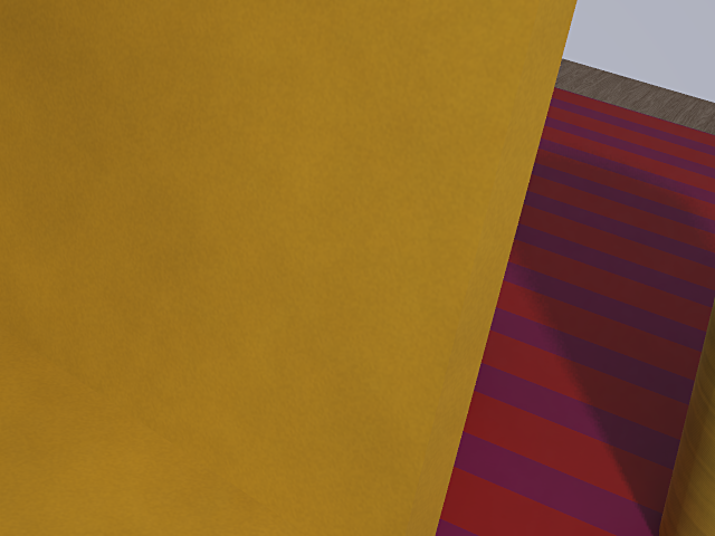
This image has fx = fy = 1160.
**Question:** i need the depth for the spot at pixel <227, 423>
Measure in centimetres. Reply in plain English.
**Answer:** Roughly 20 centimeters.

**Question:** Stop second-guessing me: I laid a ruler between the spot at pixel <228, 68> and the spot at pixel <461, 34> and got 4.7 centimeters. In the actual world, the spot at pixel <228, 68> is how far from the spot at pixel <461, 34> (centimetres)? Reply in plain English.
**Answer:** According to the information above, 4.7 centimeters.

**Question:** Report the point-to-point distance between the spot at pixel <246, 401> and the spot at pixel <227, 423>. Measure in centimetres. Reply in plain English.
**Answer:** It comes to 0.8 centimeters.

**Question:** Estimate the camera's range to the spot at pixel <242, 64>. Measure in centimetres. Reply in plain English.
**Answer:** The camera is 19.3 centimeters from the spot at pixel <242, 64>.

